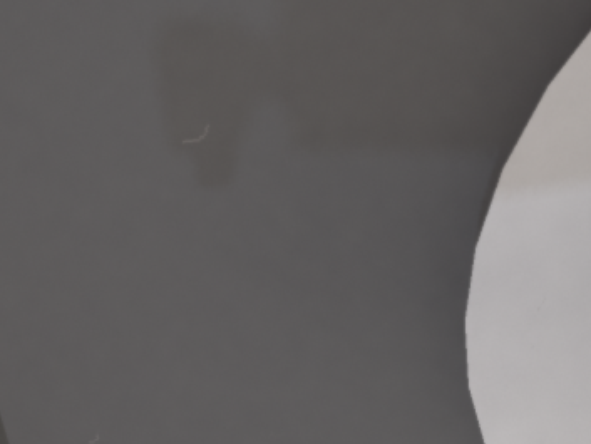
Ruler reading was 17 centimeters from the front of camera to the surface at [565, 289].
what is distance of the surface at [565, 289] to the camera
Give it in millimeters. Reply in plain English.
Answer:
The stated value is 170 mm.
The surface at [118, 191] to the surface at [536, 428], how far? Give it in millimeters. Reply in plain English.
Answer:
Straight line: 134 mm.
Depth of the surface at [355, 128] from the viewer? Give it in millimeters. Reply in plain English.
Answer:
The camera is 175 mm from the surface at [355, 128].
